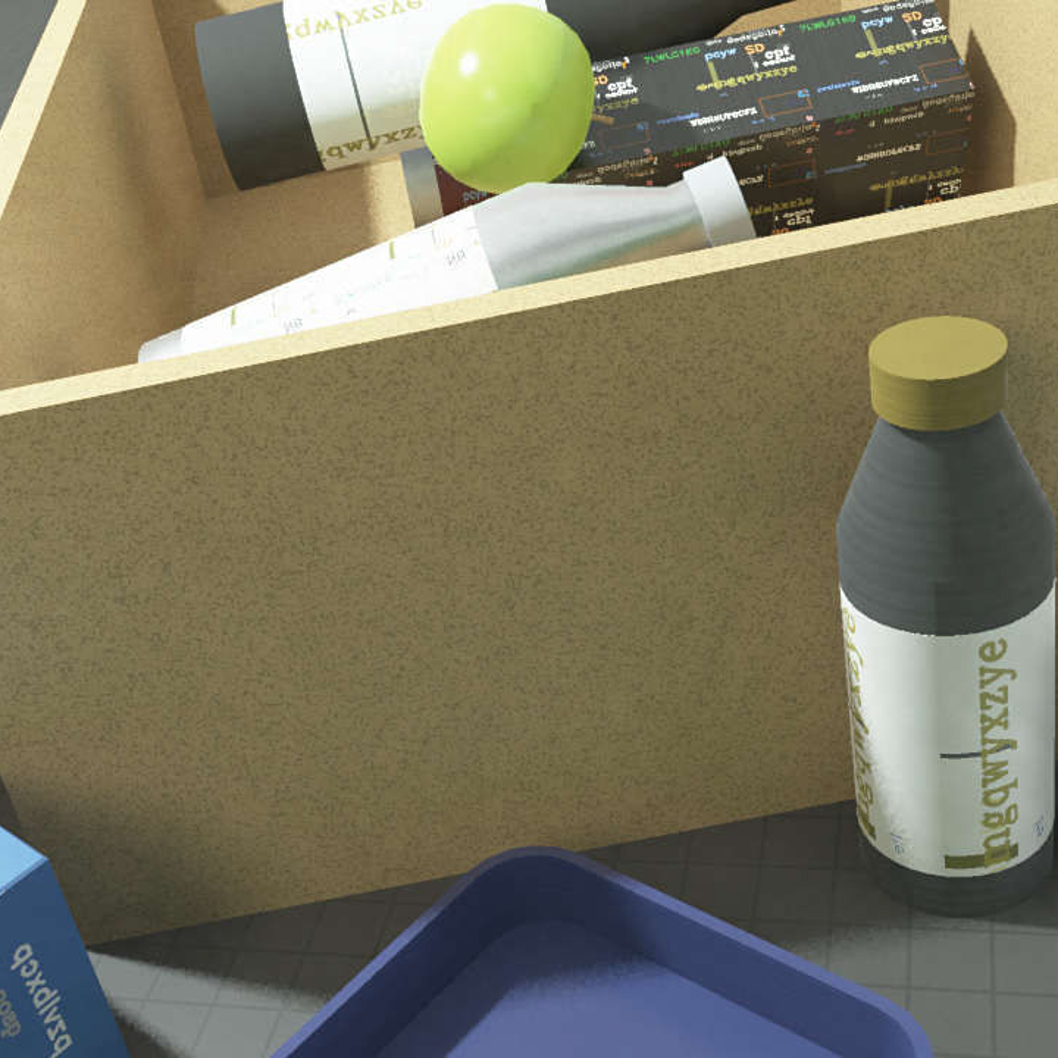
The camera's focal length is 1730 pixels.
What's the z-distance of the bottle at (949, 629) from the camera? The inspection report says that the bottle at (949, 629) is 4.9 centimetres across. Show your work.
True span ≈ 4.9 cm (as stated)
Edges: (842, 617), (1054, 617)
Span in pixels = 1054 − 842 = 212 px
Distance = focal length × true span / span in pixels = 1730 × 4.9 / 212 = 40.0 cm
